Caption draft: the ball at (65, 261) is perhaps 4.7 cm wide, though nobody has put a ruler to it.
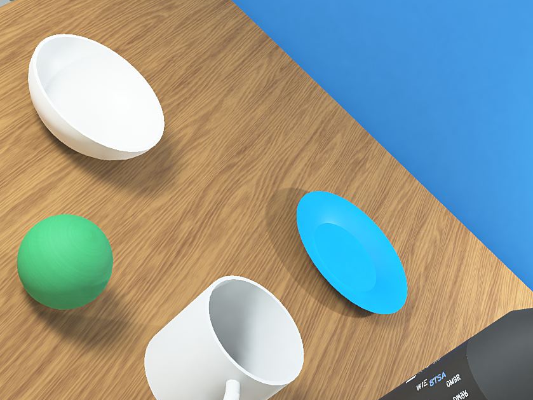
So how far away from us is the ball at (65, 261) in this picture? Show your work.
Physical size ≈ 6.5 cm
Endpoints: (17, 262), (112, 262)
Apparent size = 112 - 17 = 95 px
Focal length ≈ 930 px
Distance = focal length × physical size / apparent size = 930 × 6.5 / 95 = 63.6 cm
